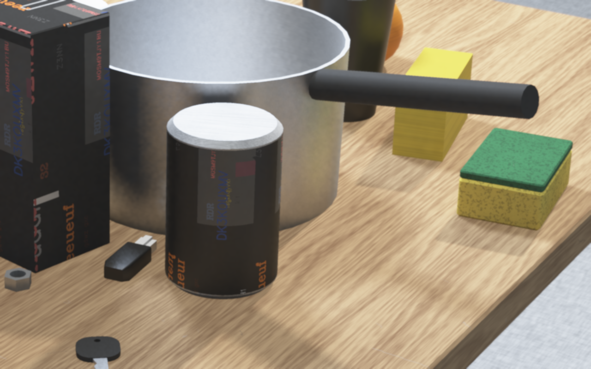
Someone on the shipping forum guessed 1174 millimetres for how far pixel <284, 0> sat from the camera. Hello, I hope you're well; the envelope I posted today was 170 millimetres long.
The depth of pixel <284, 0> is 1728 millimetres.
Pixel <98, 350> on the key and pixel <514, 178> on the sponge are 346 millimetres apart.
